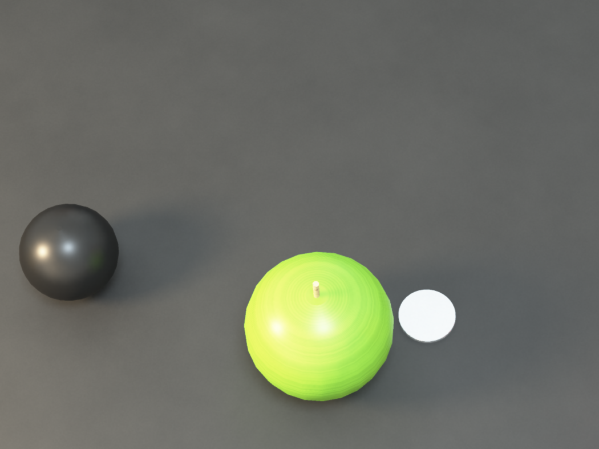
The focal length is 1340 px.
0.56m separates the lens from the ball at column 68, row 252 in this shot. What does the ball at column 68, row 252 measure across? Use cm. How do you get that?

Distance from the camera = 56.0 cm (given)
Edge pixels: (19, 252), (118, 252)
Apparent span = 118 − 19 = 99 px
Physical span = distance from the camera × apparent span ÷ focal length = 56.0 × 99 ÷ 1340 = 4.1 cm
